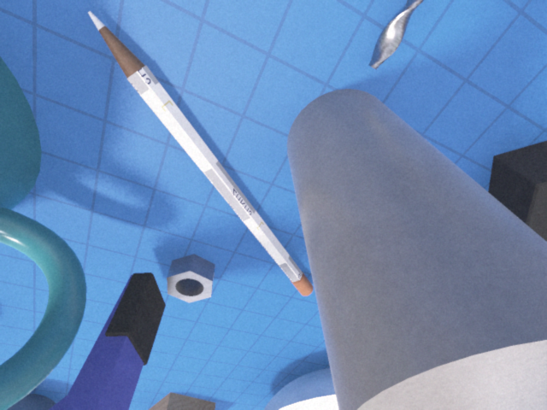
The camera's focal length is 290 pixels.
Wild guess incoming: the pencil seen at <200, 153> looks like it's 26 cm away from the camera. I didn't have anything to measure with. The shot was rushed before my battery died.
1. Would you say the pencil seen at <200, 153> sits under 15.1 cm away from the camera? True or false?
True
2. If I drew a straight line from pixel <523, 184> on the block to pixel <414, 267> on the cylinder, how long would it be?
9.1 cm
